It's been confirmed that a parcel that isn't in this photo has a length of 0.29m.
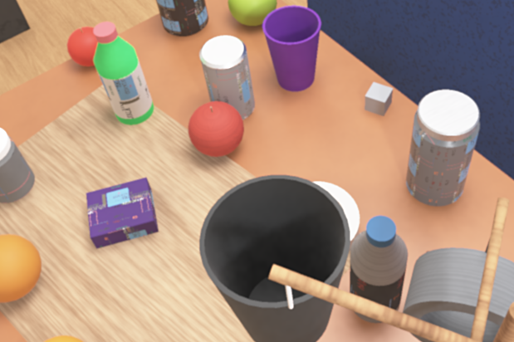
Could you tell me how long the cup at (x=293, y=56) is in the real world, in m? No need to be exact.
Around 0.13m, longest side.
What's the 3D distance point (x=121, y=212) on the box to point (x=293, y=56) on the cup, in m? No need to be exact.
My estimate is 0.32m.
